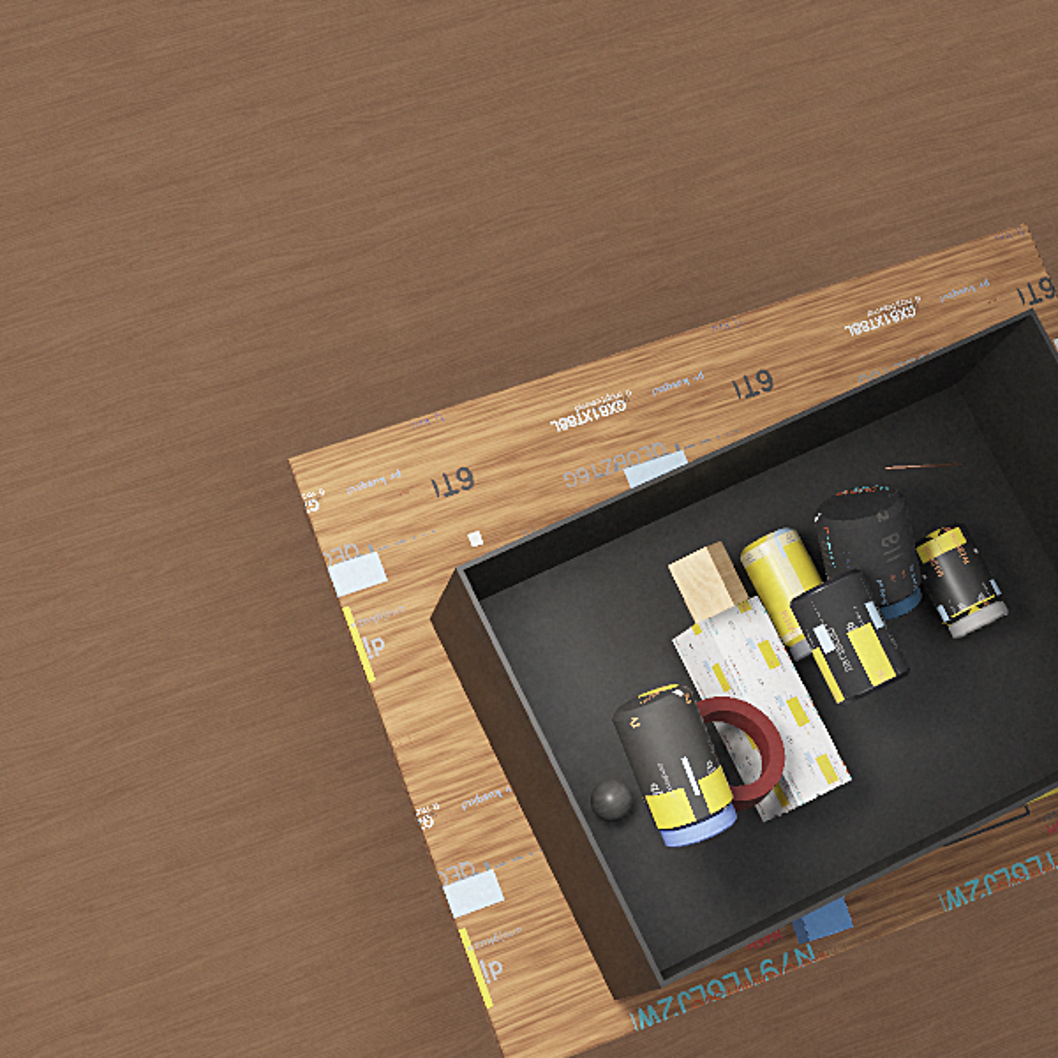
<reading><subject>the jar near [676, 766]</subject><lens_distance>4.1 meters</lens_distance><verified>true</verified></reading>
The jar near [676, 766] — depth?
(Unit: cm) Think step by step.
Depth = 410.0 cm (your figure)
So the depth is 410.0 cm.
